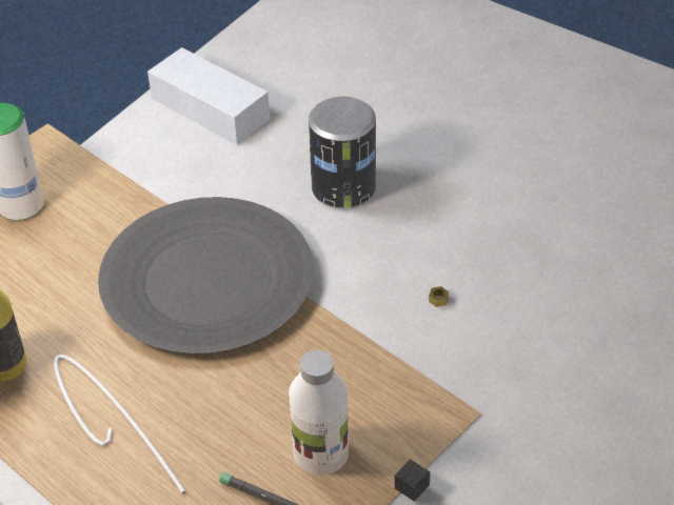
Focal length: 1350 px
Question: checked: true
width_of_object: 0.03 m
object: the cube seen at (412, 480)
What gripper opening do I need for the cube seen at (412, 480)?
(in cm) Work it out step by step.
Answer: Actual size ≈ 3.0 cm (from the question)
Answer: 3.0 cm
